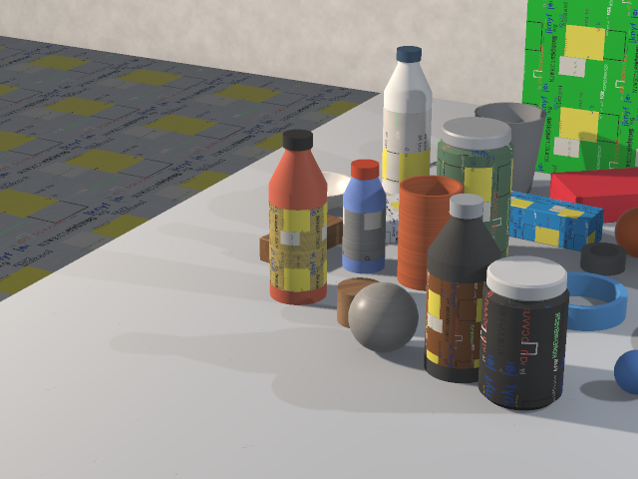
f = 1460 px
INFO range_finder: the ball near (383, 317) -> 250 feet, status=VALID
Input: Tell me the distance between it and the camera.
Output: About 4.4 feet, going by the photo. Is 250 feet a typo?
